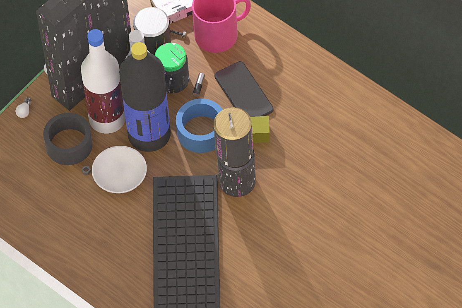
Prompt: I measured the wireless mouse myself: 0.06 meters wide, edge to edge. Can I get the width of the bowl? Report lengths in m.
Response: About 0.11 meters

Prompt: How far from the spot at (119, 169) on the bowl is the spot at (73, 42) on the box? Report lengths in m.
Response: About 0.28 meters

